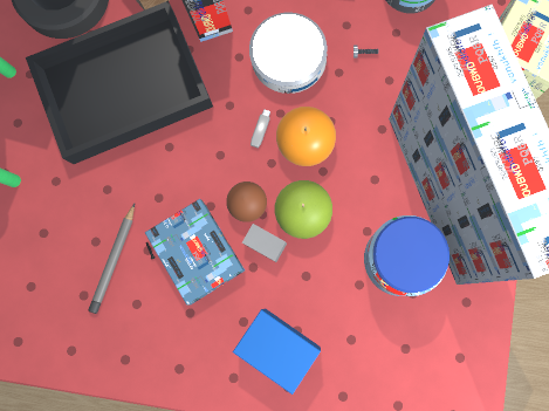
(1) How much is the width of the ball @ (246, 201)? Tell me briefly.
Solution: Edge to edge, the ball @ (246, 201) spans 41mm.
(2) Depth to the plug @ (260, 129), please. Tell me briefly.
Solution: The plug @ (260, 129) has a depth from the camera of 774mm.
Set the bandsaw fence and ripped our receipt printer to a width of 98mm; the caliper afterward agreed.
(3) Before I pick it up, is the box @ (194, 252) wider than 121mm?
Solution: No.
